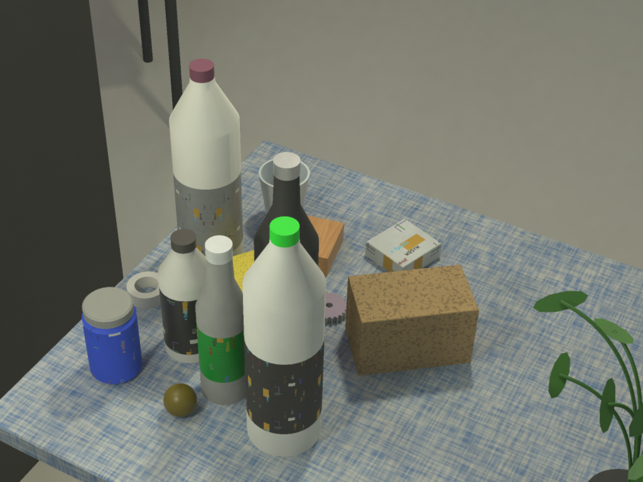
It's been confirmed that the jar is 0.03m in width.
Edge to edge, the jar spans 0.03m.
